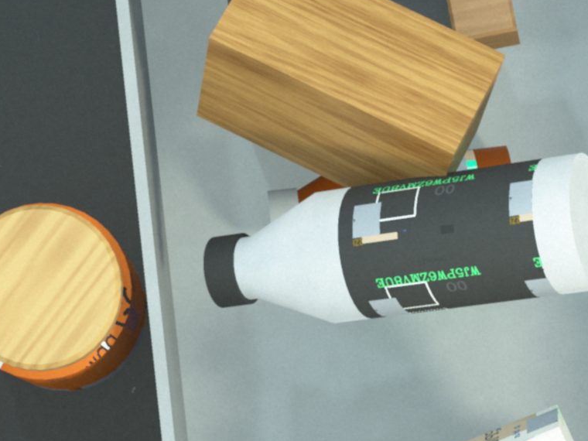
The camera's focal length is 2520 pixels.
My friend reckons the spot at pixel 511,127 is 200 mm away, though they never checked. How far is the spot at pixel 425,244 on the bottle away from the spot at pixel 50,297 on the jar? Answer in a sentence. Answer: That's roughly 152 mm.
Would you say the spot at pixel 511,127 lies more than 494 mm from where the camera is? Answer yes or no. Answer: Yes
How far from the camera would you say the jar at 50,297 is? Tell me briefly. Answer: 1010 mm from the camera.
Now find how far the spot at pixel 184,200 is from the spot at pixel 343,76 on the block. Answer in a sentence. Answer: They're about 163 mm apart.
